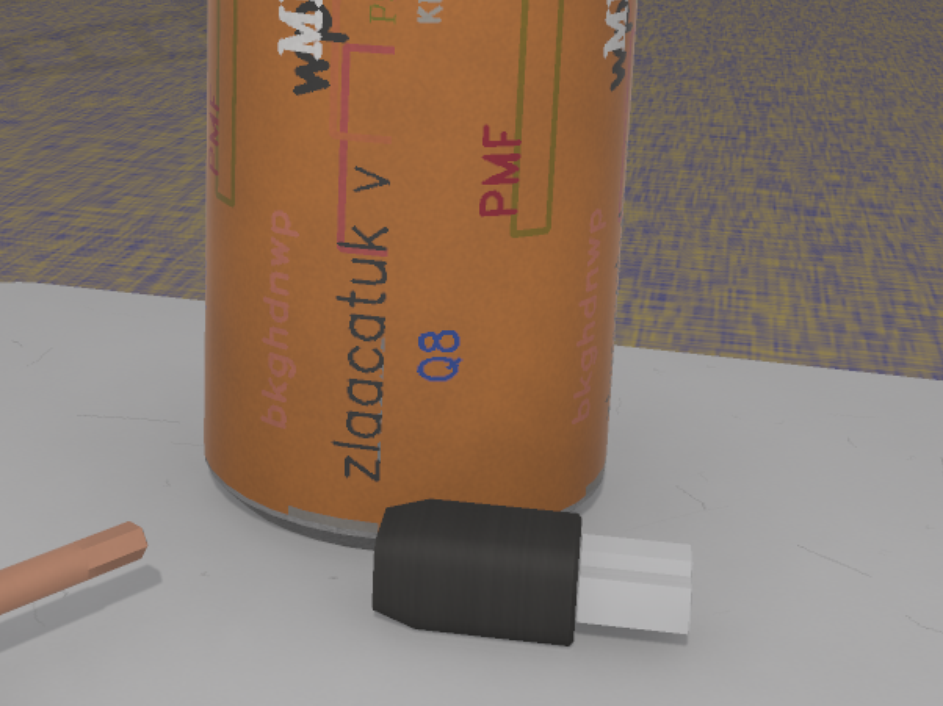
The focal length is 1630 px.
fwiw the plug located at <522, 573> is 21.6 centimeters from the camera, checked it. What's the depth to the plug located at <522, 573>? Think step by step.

Distance = 21.6 cm, as given
No estimate is needed, so the answer is 21.6 cm.
